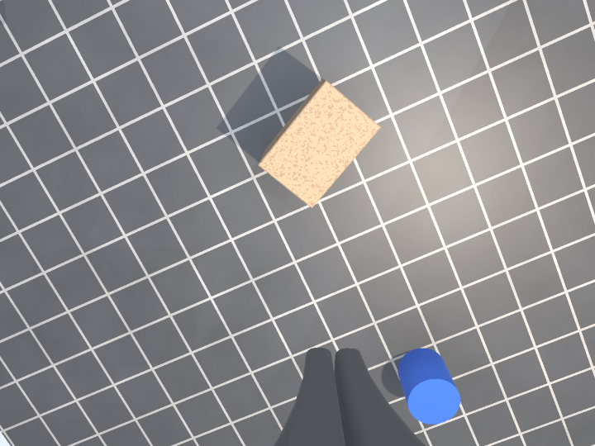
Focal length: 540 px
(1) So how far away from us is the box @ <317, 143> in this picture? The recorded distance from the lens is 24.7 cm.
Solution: 24.7 cm
